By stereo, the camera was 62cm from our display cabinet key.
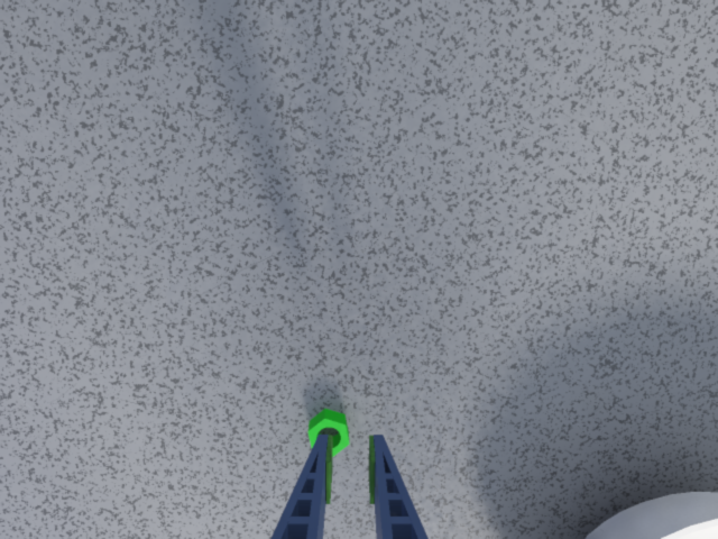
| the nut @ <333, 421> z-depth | 18.2cm |
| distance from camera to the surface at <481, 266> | 17.9cm |
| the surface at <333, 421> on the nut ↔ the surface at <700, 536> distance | 18.8cm |
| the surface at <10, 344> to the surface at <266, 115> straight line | 13.9cm |
